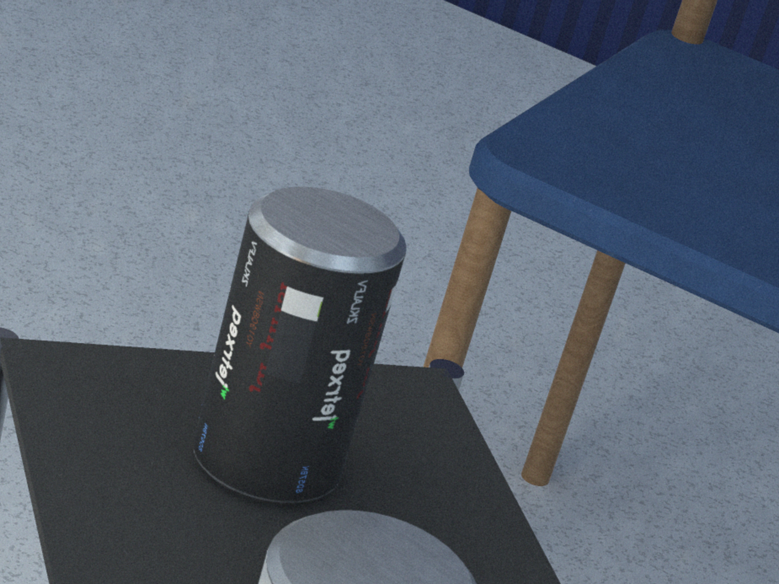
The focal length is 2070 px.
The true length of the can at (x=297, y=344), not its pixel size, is 13.4 cm.
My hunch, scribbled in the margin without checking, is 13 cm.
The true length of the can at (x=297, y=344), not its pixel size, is 13.4 cm.
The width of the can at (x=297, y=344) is 6.5 cm.
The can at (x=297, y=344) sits 83.5 cm from the camera.
